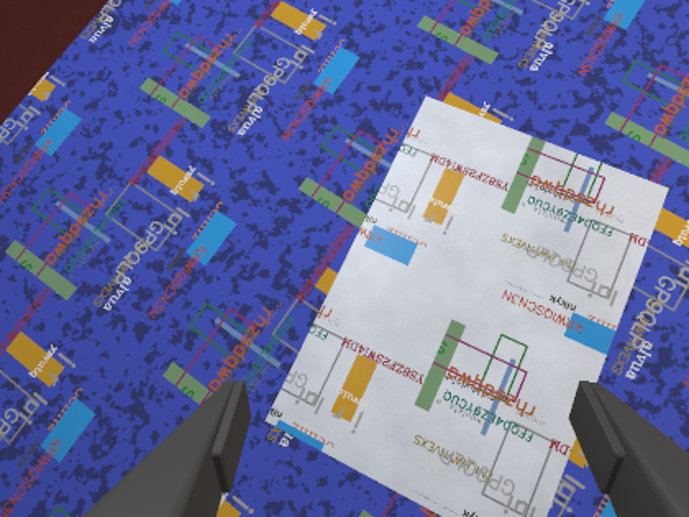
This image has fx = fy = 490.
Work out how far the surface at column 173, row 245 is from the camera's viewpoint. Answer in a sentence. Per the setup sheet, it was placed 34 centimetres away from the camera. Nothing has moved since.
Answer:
The z-distance from the camera to the surface at column 173, row 245 is 34 centimetres.
